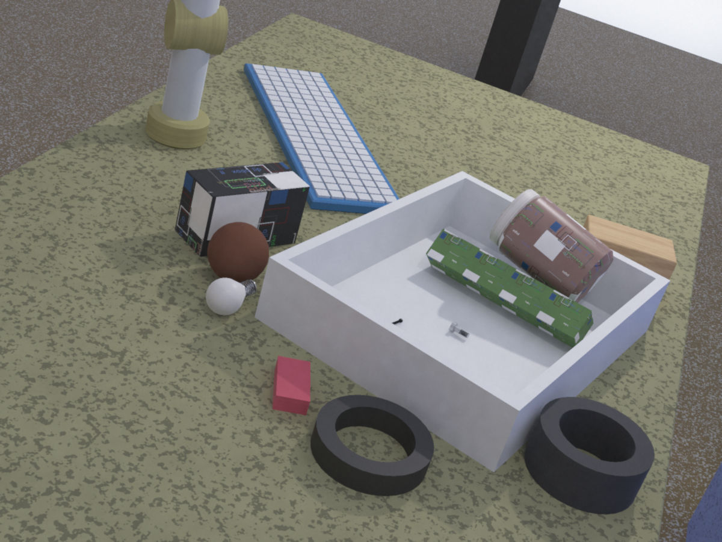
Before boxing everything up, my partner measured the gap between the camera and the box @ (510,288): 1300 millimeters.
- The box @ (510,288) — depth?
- The z-distance from the camera to the box @ (510,288) is 1300 millimeters.
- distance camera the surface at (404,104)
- Relative to the camera, the surface at (404,104) sits at a depth of 1840 millimeters.
